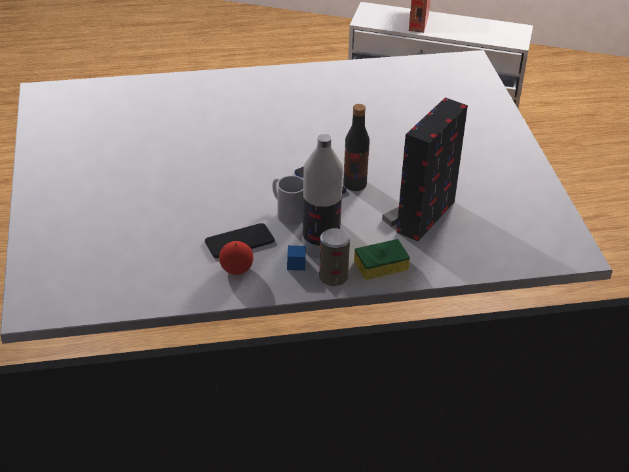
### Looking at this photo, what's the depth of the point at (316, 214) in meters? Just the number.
2.3

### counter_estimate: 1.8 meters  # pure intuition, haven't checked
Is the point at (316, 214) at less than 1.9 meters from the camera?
No

